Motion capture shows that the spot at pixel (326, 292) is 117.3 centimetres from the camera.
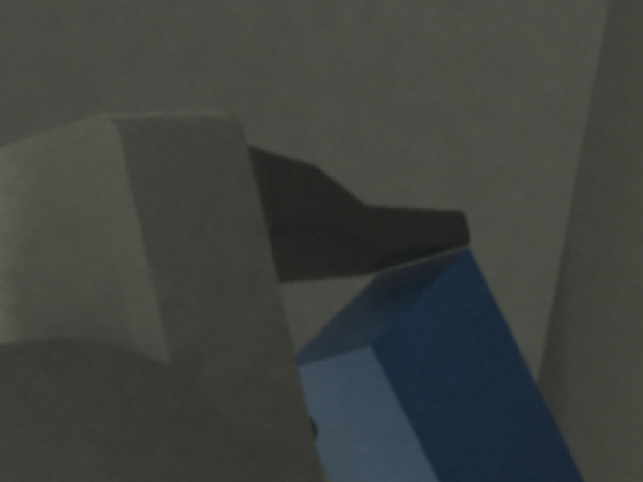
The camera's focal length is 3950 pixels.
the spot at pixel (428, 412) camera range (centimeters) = 43.6
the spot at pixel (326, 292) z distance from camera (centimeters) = 117.3
